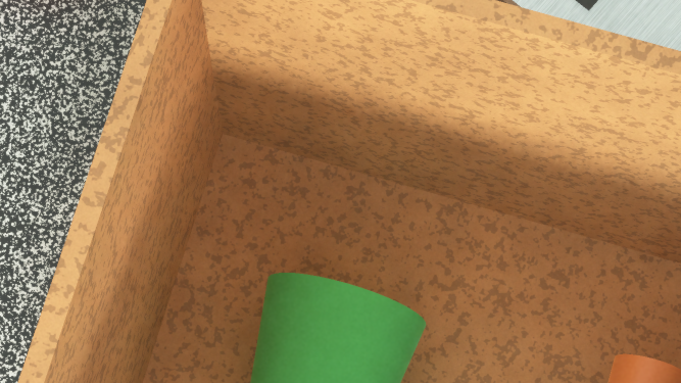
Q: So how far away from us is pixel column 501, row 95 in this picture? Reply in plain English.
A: It's about 74.4 centimeters away.
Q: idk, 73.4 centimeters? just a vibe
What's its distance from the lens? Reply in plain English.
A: The camera is 74.4 centimeters from pixel column 501, row 95.
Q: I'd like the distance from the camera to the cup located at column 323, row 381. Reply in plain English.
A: Around 80.2 centimeters.
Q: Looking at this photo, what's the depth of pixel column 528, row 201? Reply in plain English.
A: It's about 86 centimeters away.
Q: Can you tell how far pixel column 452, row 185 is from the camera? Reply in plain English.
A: The camera is 86.9 centimeters from pixel column 452, row 185.
